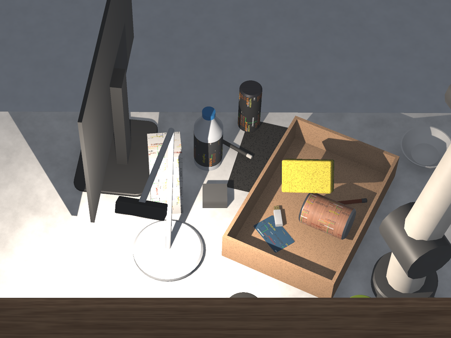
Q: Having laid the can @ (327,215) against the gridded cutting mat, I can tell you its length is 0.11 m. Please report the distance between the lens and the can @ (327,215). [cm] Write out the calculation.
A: Real size = 11.0 cm (as stated)
Endpoints: (302, 205), (351, 225)
Size in the image = √((351 - 302)² + (225 - 205)²) = 53 px
Focal length ≈ 1120 px
Distance from the camera = focal length × real size / size in the image = 1120 × 11.0 / 53 = 232.5 cm
